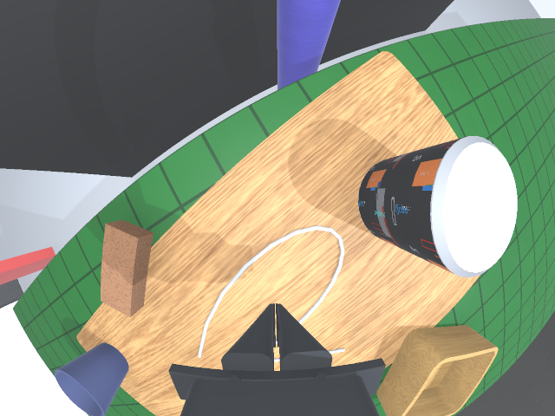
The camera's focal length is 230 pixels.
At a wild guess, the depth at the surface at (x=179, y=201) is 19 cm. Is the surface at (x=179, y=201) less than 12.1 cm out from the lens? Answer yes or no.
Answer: No
